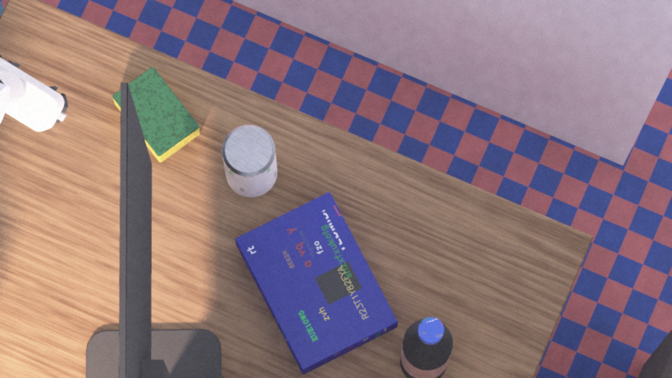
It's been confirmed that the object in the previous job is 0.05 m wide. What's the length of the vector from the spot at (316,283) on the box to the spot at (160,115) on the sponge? It's about 0.3 m.
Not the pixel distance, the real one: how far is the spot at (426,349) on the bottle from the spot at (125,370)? They're about 0.45 m apart.
